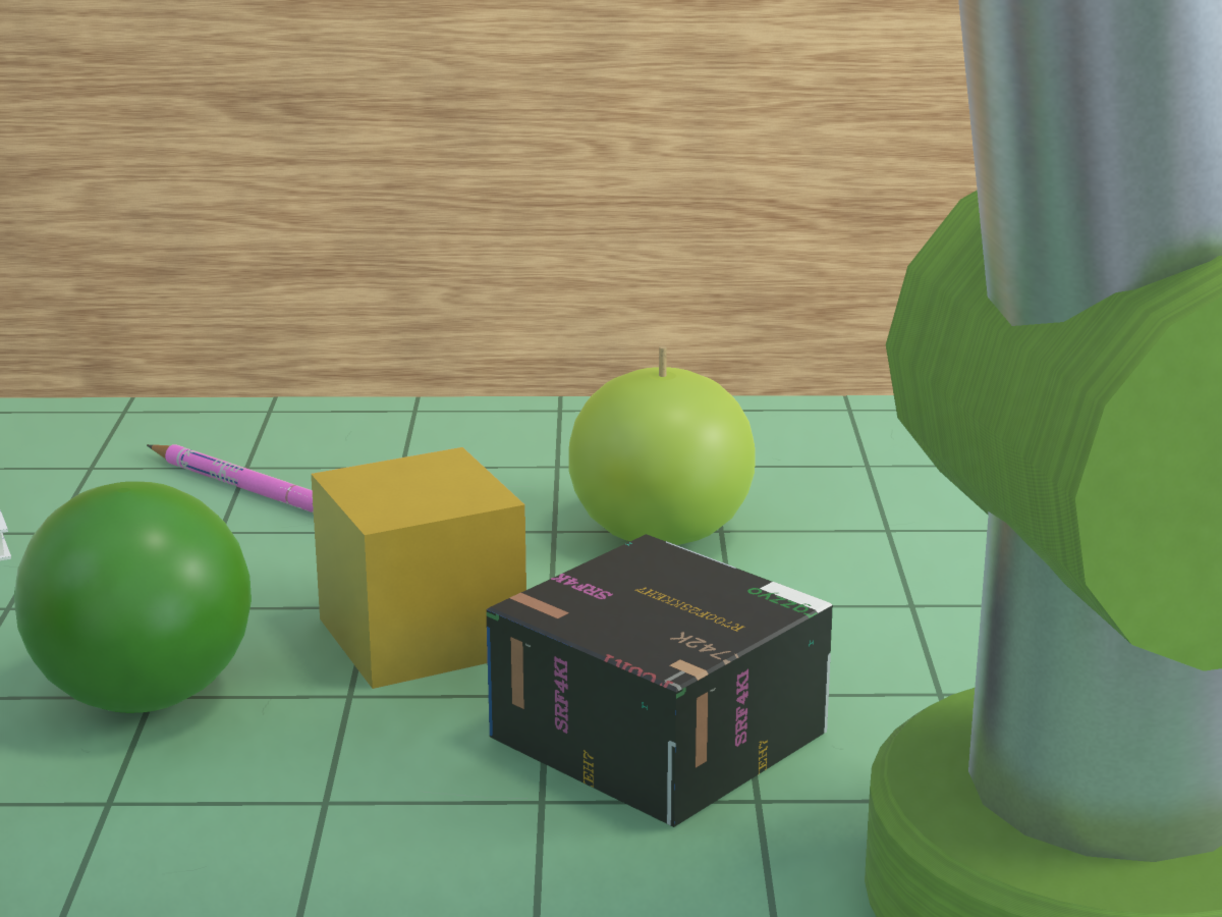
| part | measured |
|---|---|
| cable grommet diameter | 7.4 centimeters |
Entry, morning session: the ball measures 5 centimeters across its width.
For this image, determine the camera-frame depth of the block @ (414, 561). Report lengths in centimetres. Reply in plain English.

The camera is 45.8 centimeters from the block @ (414, 561).

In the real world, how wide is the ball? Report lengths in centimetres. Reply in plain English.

No need to estimate: it's 5 centimeters.

